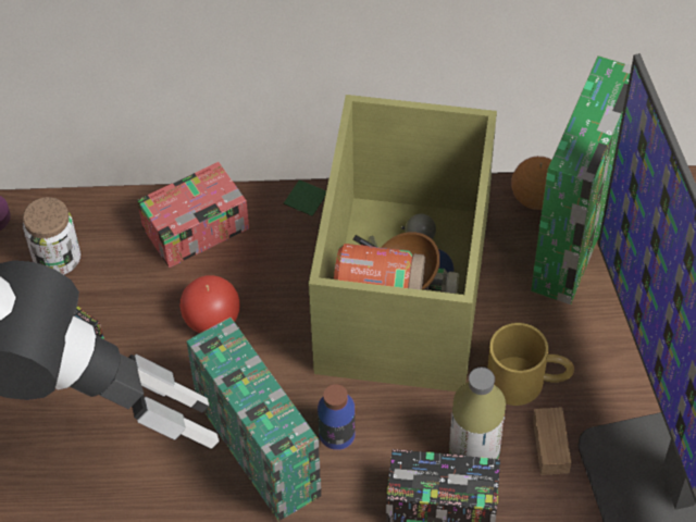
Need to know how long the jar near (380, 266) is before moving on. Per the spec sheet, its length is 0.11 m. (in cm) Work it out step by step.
True span ~ 11.0 cm (as stated)
No estimate is needed, so the answer is 11.0 cm.
